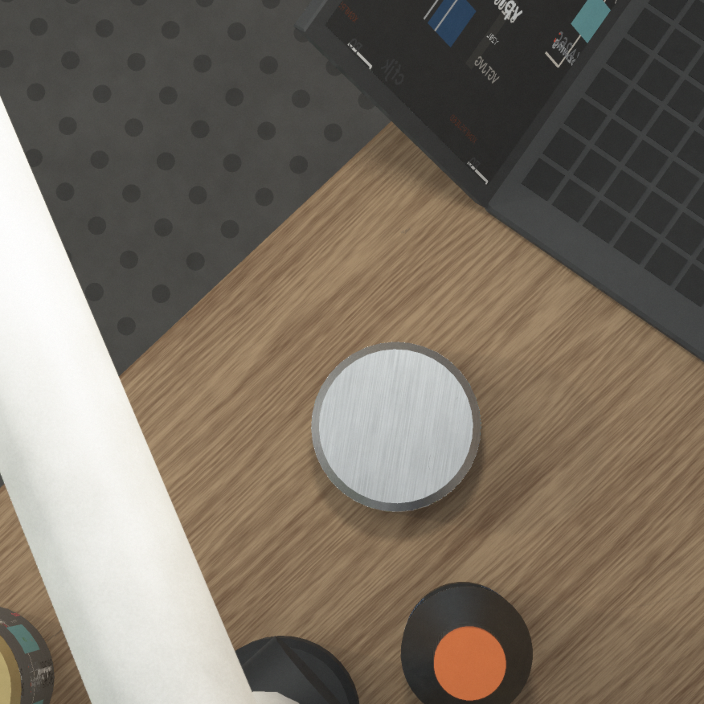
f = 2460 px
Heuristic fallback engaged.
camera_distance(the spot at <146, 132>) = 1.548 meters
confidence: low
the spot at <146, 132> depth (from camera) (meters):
2.031
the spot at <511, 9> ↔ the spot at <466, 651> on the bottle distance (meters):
0.343
